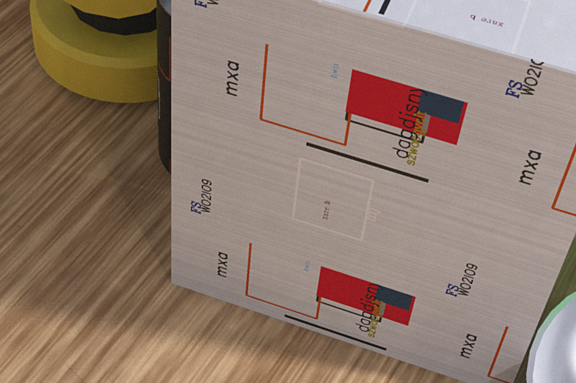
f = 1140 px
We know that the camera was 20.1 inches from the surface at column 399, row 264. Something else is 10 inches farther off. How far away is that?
That comes to 30.1 inches.
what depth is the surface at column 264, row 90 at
The depth is 18.2 inches.
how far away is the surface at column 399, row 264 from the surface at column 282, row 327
It comes to 3.4 inches.
